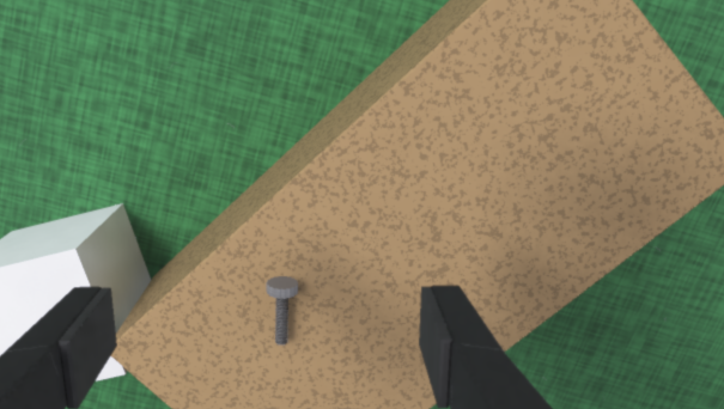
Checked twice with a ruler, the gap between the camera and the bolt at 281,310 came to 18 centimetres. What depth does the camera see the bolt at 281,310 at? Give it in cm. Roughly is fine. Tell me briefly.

The depth is 18 centimetres.

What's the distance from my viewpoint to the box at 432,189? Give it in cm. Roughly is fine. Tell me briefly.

The camera is 18 centimetres from the box at 432,189.

